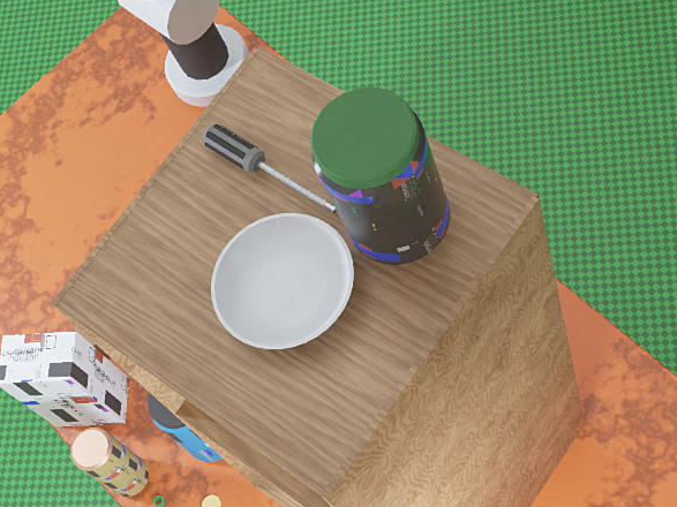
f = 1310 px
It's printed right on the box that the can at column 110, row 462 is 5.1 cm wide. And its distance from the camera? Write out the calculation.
True size = 5.1 cm (given)
Endpoints: (96, 480), (123, 445)
Size in pixels = √((123 - 96)² + (480 - 445)²) = 44 px
Distance = focal length · true size / size in pixels = 1310 · 5.1 / 44 = 151.8 cm
